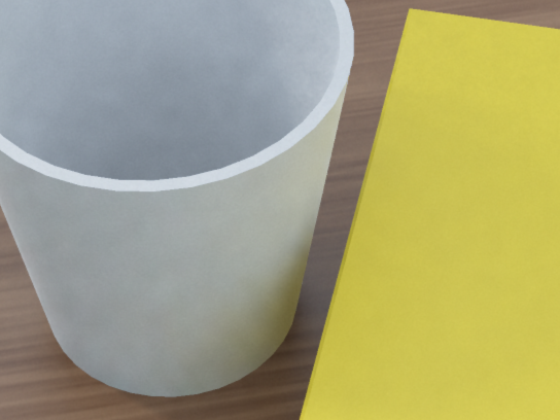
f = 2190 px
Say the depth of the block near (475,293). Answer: Around 47.4 centimeters.
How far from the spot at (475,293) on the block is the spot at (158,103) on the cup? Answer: Around 10.1 centimeters.
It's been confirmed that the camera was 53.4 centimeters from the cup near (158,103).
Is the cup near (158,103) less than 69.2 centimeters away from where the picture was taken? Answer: Yes.
